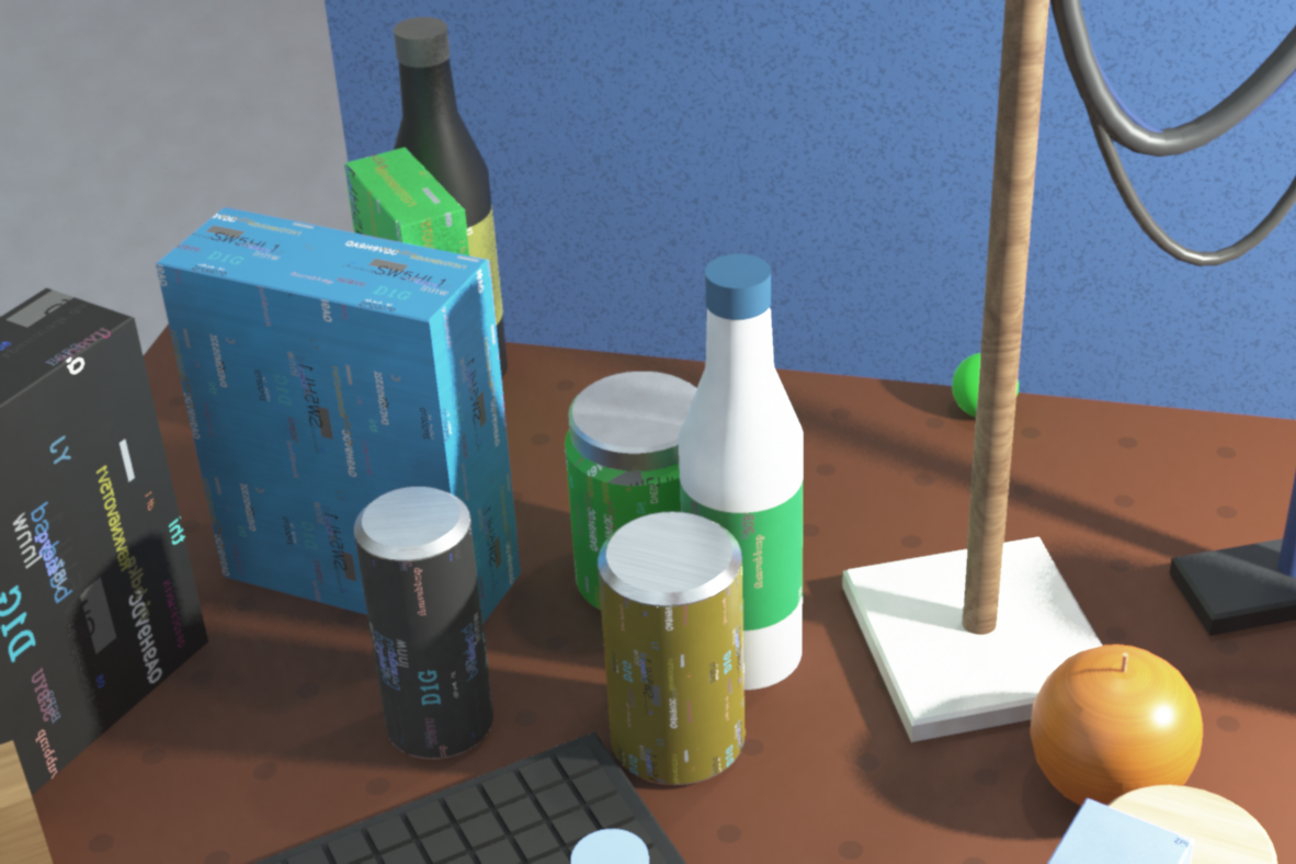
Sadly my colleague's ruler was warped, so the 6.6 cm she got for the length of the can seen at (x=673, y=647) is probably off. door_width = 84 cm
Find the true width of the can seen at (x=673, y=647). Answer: 6.4 cm
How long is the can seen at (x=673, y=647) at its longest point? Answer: 13.2 cm
